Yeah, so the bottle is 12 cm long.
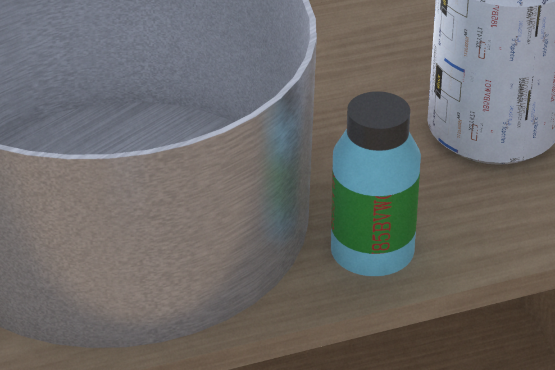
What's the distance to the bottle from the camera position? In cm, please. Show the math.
True span ≈ 12.0 cm (given)
Edges: (371, 276), (379, 91)
Span in pixels = sqrt((379 - 371)^2 + (276 - 91)^2) = 185 px
Focal length ≈ 1540 px
Depth = focal length * true span / span in pixels = 1540 * 12.0 / 185 = 99.9 cm
